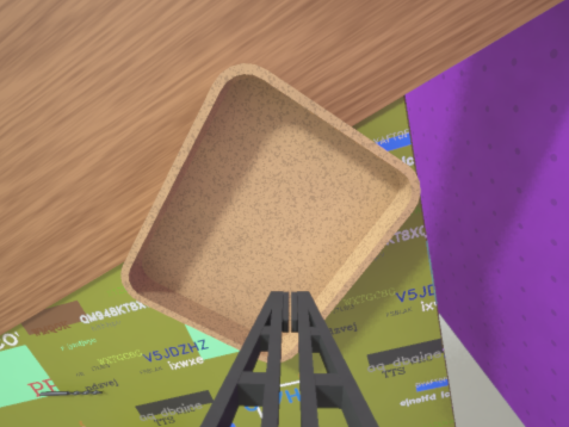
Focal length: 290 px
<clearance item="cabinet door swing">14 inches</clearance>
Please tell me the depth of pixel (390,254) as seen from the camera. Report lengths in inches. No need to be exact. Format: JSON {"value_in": 9}
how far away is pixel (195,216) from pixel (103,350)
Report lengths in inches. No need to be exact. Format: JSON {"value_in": 6}
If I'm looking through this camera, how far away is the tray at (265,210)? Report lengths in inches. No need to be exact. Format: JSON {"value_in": 8}
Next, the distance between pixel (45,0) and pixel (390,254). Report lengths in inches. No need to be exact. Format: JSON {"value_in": 11}
